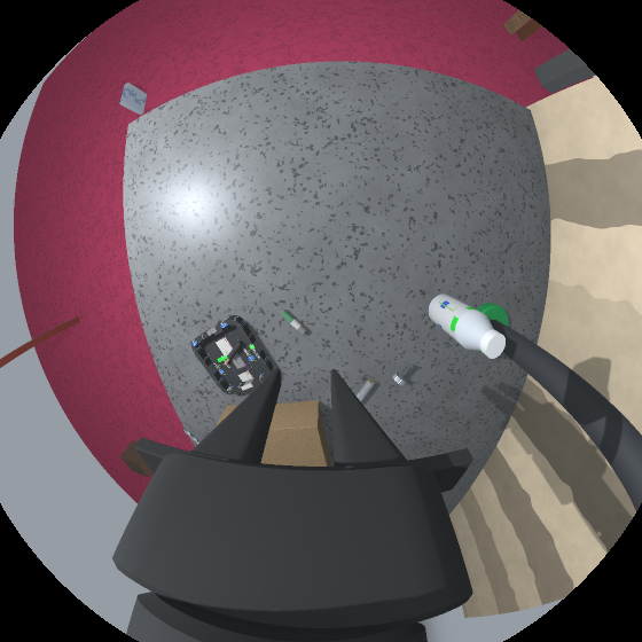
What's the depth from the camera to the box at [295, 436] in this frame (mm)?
338 mm
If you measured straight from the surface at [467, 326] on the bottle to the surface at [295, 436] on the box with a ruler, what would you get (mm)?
299 mm
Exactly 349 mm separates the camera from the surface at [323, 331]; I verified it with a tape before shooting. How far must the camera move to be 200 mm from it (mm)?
149 mm
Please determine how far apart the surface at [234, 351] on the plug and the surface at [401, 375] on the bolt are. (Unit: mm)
276 mm
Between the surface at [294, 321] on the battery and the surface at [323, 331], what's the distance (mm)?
49 mm
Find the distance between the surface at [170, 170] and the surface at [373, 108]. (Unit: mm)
332 mm
